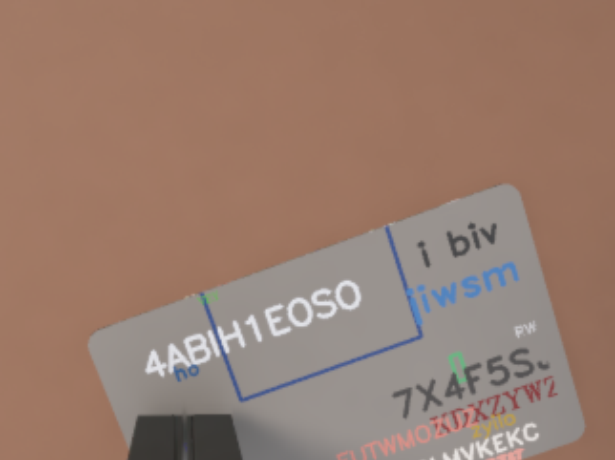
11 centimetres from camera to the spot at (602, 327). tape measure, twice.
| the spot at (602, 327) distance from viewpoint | 11 centimetres |
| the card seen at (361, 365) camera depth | 10.2 centimetres |
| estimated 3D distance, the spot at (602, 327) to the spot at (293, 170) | 5.6 centimetres |
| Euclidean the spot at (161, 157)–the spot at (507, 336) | 6.1 centimetres |
